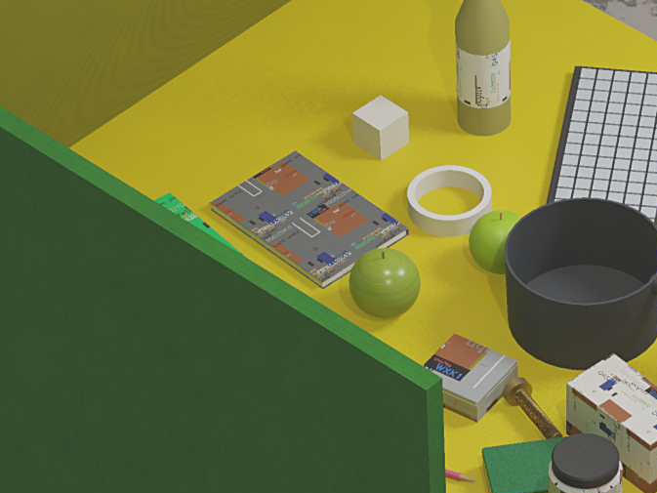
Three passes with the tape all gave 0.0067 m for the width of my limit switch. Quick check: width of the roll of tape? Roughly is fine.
approx. 0.1 m
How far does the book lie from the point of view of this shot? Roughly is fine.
approx. 4.4 m
